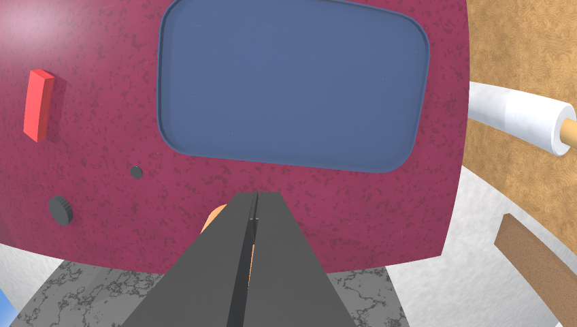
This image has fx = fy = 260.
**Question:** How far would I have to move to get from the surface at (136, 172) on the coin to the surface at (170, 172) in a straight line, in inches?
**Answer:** ~2 inches

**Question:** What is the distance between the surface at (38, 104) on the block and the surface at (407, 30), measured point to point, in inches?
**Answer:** ~18.8 inches

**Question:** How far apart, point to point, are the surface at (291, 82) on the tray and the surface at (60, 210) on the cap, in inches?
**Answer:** ~16 inches

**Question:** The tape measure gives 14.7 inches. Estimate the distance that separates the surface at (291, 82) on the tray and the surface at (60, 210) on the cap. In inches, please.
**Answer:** 14.7 inches

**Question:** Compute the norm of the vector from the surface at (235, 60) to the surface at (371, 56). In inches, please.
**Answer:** ~5.1 inches

